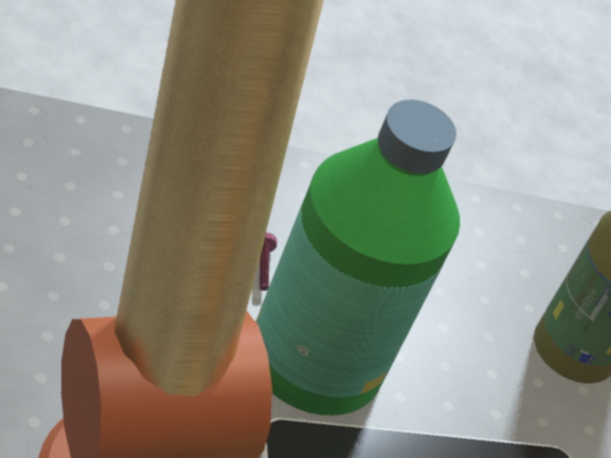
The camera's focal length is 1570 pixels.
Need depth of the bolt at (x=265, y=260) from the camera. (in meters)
0.775 m
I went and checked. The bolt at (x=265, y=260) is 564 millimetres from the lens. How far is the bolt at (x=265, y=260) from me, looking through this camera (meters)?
0.564 m
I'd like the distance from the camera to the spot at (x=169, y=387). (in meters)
0.414 m
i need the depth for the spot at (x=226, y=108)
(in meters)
0.362 m
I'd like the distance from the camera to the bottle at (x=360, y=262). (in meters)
0.477 m
